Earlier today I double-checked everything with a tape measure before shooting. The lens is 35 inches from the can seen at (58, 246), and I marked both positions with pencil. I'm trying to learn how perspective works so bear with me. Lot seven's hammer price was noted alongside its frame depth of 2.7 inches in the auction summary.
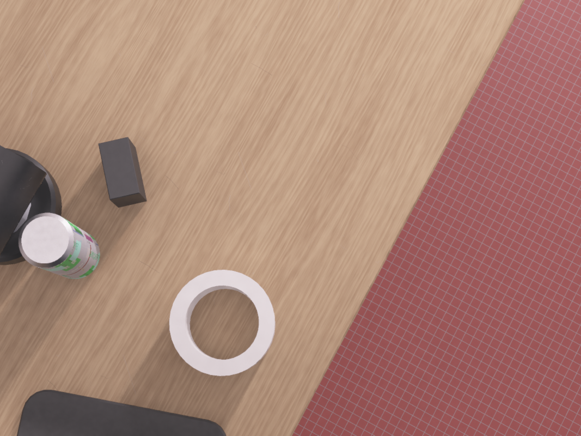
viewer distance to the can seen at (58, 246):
35 inches
